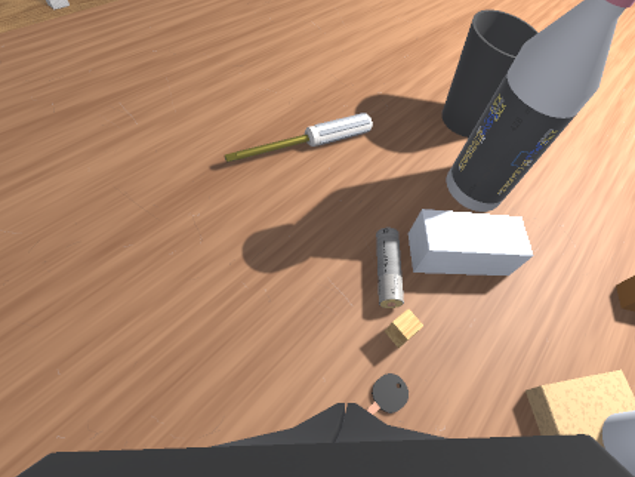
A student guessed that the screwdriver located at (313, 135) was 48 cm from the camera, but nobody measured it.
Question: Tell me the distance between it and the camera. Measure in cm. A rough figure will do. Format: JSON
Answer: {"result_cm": 38}

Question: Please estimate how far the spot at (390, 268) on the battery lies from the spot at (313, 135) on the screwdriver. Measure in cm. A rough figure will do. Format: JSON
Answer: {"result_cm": 16}

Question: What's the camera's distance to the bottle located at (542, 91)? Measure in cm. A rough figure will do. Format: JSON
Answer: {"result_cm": 26}

